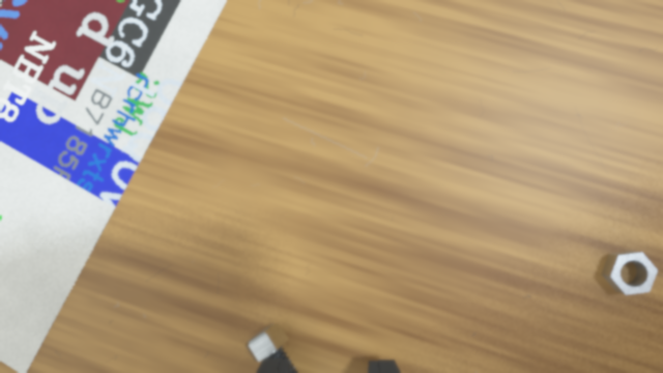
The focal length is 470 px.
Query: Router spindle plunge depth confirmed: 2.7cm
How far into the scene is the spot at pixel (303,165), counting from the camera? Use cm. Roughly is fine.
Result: 13cm
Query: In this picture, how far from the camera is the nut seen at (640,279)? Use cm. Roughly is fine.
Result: 12cm
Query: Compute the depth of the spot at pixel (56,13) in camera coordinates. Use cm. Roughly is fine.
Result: 14cm
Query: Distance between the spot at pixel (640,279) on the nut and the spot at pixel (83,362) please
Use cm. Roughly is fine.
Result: 15cm
